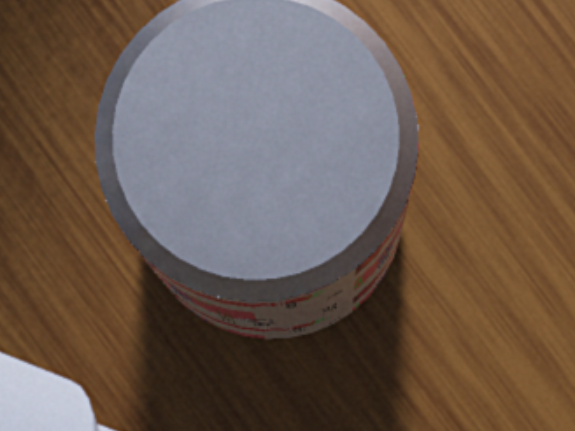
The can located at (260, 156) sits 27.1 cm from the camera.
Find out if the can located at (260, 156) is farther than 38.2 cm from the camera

No

